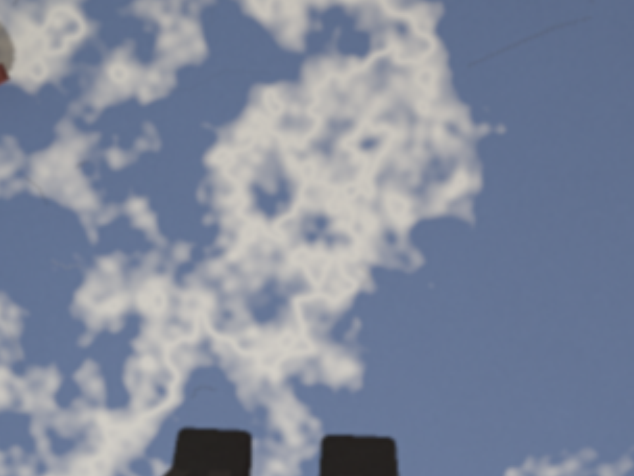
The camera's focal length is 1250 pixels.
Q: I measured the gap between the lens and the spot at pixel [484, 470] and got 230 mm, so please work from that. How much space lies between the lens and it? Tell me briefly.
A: Seen from the camera, the spot at pixel [484, 470] lies at a depth of 230 mm.
